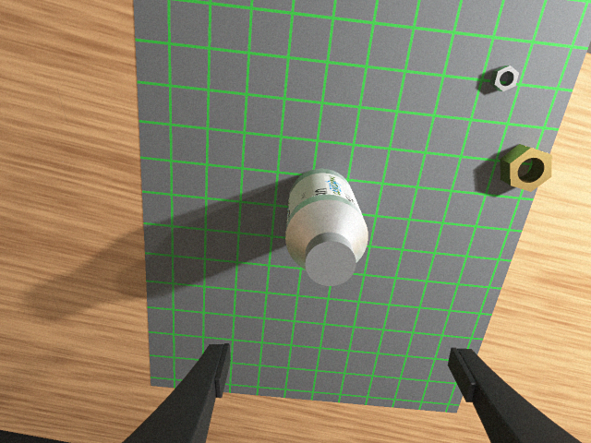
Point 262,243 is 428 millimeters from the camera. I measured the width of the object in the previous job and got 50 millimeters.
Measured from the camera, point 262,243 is 428 millimeters away.
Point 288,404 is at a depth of 519 millimeters.
